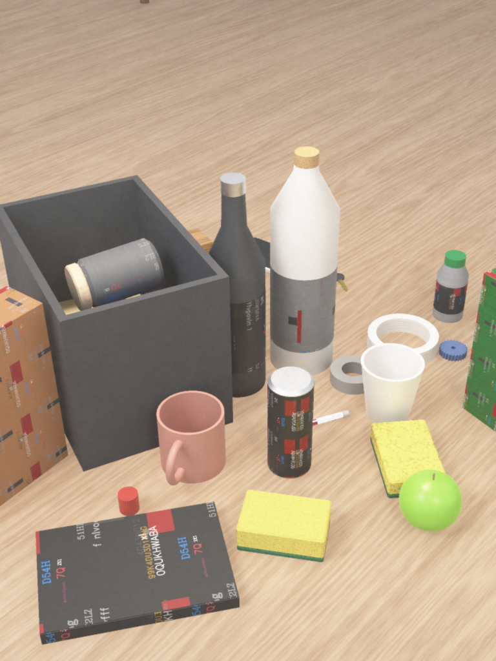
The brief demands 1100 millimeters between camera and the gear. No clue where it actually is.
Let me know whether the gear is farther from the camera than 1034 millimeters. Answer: Yes.
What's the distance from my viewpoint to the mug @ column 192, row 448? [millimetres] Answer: Around 1055 millimeters.
